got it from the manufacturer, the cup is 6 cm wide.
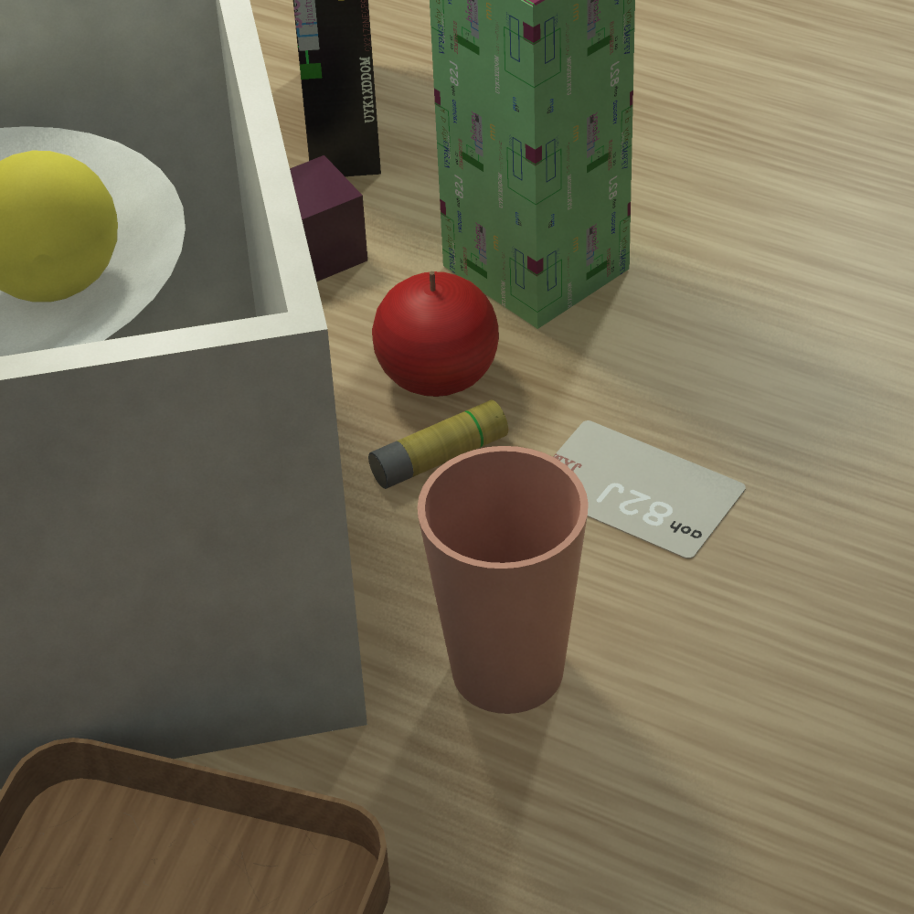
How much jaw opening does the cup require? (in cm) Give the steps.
Real span ≈ 6.0 cm (given)
There's nothing to calculate: the width is 6.0 cm.
